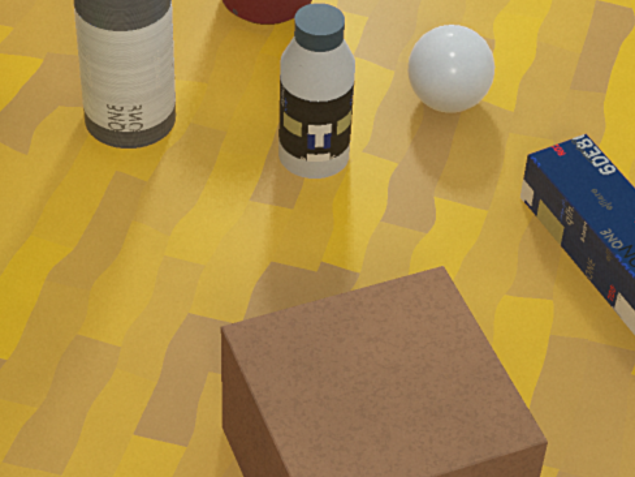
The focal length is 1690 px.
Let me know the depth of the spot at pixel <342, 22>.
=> 1007 mm
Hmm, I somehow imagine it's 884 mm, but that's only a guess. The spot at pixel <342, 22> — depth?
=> 1007 mm
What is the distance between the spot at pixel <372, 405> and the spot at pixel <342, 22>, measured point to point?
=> 270 mm
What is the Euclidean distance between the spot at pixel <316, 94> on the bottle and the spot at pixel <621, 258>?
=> 206 mm
